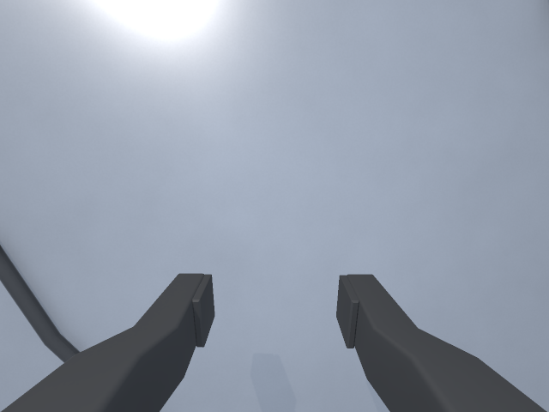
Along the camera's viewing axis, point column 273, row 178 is 121 mm out.
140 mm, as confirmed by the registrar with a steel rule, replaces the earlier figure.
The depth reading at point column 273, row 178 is 140 mm.
